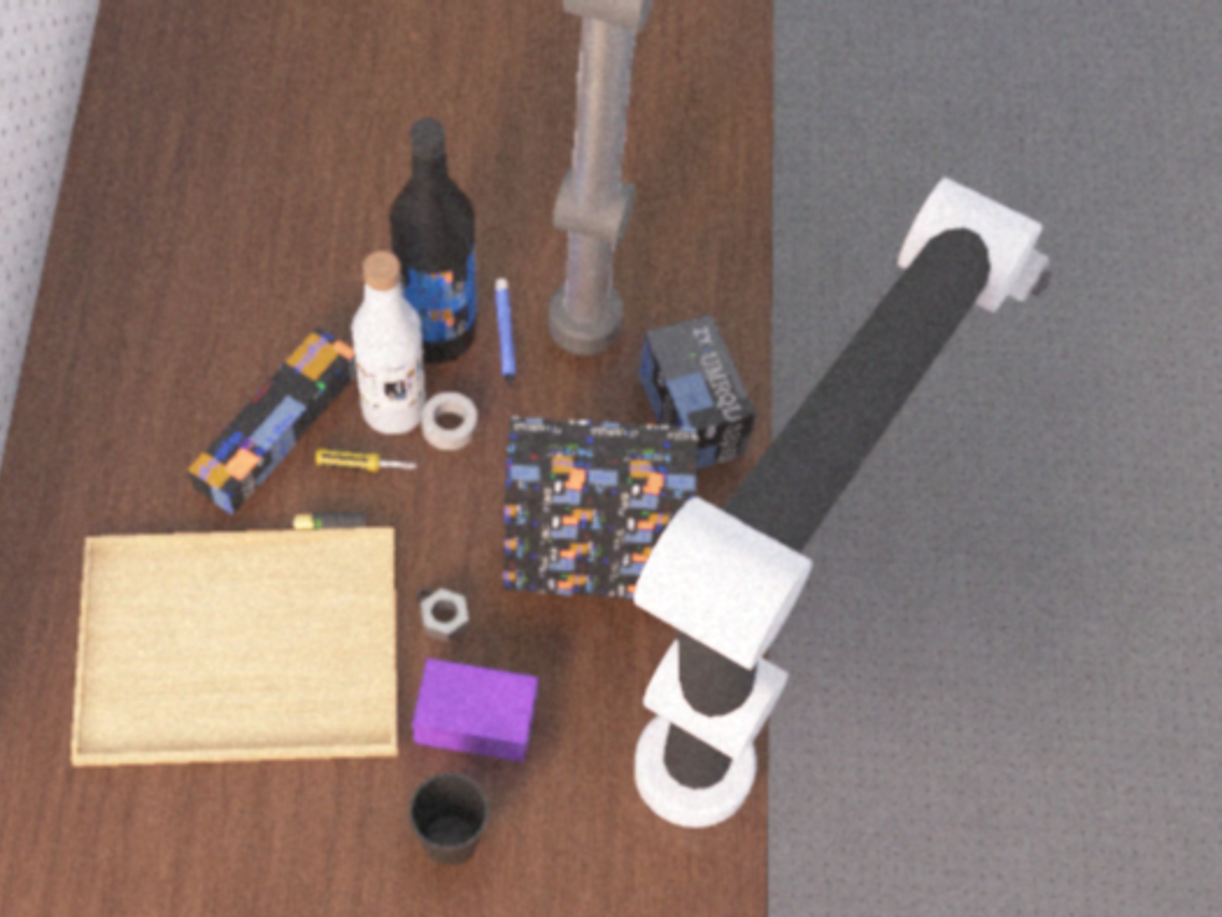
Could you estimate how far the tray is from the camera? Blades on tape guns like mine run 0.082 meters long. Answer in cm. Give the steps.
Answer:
Physical size: about 28.2 cm
Edges: (81, 651), (395, 641)
Size in pixels = sqrt((395 - 81)^2 + (651 - 641)^2) = 314 px
Focal length: about 1880 px
Depth = focal length * physical size / size in pixels = 1880 * 28.2 / 314 = 168.8 cm
